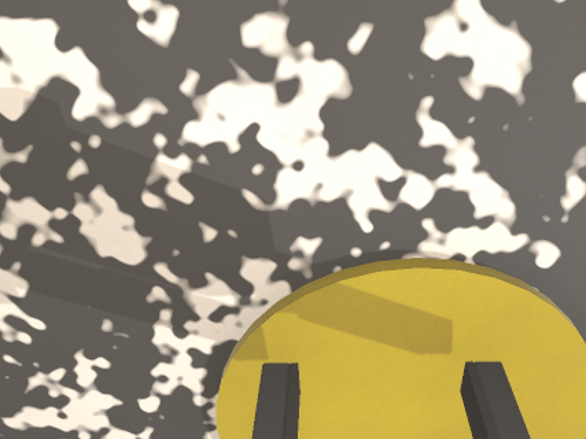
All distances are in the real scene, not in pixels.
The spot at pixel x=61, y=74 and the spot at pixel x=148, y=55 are 0.7 inches apart.
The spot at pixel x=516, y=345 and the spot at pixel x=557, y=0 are 2.9 inches apart.
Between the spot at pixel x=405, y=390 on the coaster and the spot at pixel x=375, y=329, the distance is 0.8 inches.
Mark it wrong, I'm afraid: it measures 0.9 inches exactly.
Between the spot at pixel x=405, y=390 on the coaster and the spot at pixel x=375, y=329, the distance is 0.9 inches.
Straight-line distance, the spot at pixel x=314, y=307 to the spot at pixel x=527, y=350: 2.2 inches.
